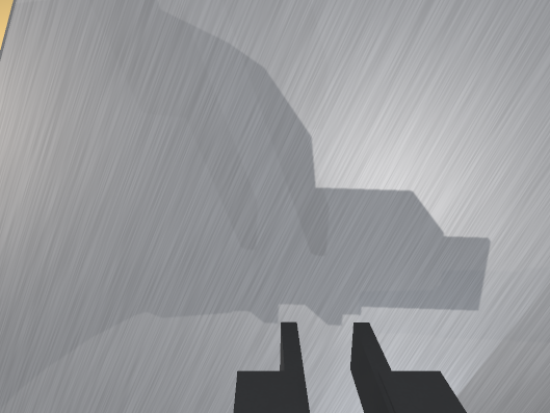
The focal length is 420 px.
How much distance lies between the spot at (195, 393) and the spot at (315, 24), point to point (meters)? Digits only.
0.128
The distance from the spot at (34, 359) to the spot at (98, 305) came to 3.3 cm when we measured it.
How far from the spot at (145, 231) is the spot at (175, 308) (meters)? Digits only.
0.028
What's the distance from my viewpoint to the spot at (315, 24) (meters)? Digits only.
0.117
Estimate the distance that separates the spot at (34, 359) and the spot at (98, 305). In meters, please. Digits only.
0.033
